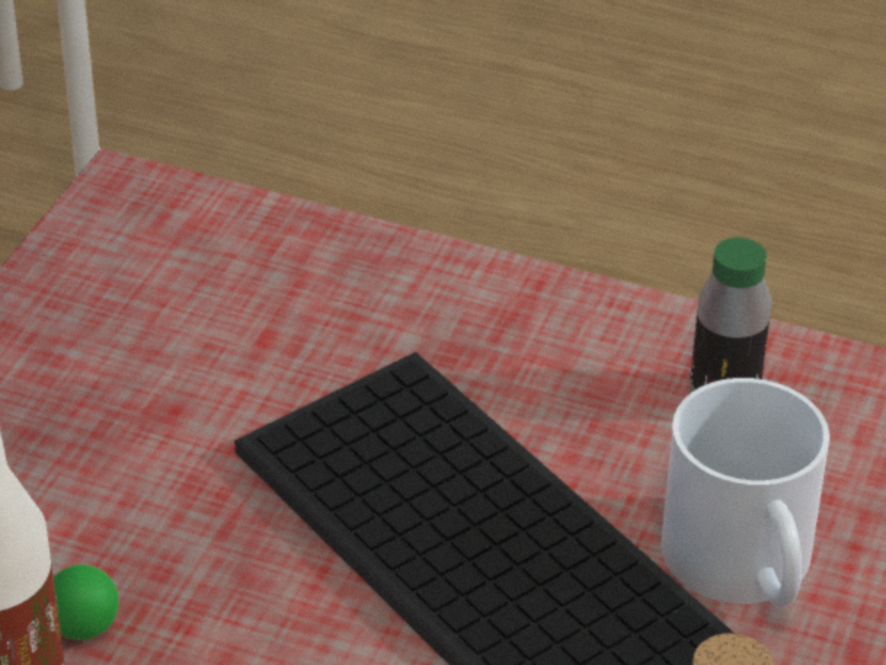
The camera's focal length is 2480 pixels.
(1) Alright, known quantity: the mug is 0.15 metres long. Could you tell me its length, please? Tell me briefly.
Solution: It's 0.15 metres, as stated.
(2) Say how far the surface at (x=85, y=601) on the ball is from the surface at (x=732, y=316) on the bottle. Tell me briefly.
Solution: I get 0.49 metres.
